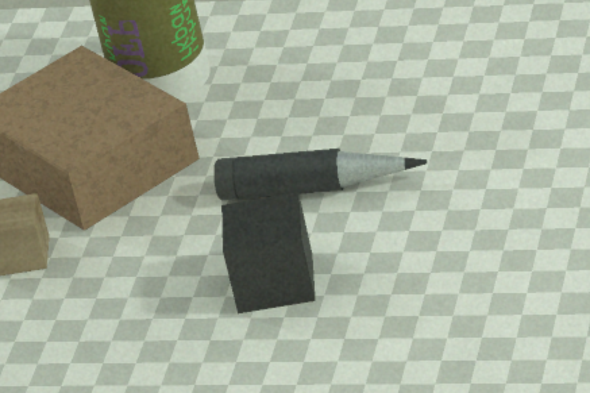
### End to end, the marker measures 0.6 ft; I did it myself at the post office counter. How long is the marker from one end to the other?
0.6 ft

